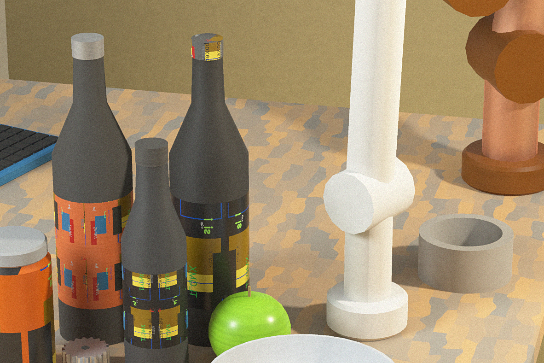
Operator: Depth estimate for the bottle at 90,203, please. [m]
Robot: Approx. 1.85 m
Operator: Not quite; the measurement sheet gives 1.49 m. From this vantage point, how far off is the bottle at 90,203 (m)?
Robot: 1.49 m
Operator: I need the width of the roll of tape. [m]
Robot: Approx. 0.08 m
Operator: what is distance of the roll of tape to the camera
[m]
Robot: Approx. 1.62 m
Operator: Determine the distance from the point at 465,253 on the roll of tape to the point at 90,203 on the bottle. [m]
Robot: Approx. 0.32 m
